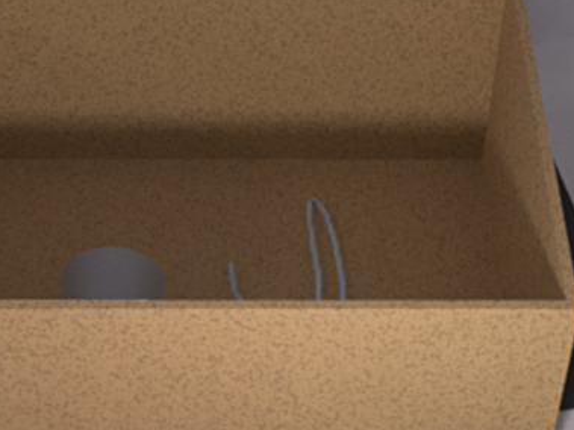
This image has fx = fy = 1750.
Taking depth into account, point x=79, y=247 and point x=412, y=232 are 22.7 centimetres apart.
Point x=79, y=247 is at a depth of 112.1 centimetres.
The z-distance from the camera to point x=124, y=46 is 111.2 centimetres.
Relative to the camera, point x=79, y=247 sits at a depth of 112.1 centimetres.
